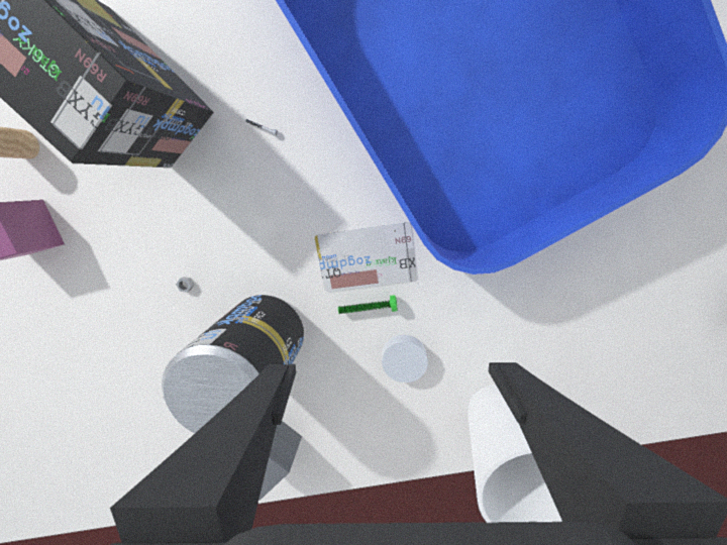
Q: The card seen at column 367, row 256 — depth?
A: 30.8 centimeters or so.
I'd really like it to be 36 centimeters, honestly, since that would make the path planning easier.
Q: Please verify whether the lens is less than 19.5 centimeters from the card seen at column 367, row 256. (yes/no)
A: no
